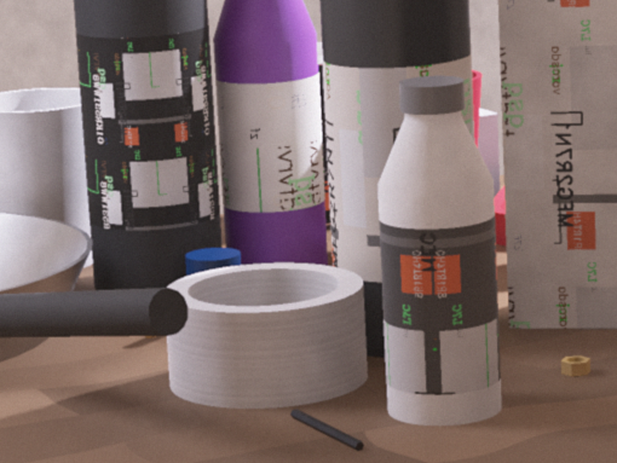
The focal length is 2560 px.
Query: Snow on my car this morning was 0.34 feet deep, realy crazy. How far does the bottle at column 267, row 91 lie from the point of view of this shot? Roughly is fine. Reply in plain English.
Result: Along the camera's viewing axis, the bottle at column 267, row 91 is 5 feet out.
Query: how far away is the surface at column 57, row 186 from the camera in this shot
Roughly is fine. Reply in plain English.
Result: The depth of the surface at column 57, row 186 is 5 feet.
